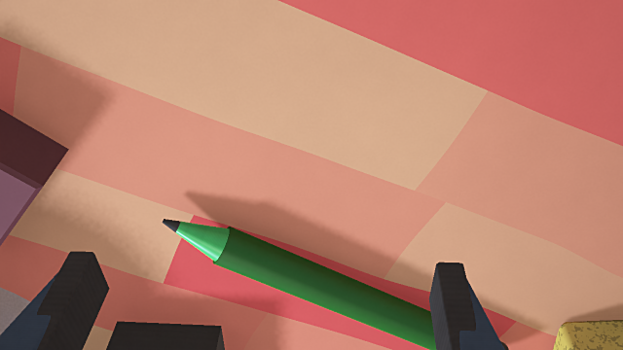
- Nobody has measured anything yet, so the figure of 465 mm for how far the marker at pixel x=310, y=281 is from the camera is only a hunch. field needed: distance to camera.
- 175 mm
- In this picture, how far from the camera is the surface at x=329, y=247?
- 181 mm
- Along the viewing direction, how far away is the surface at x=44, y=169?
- 146 mm
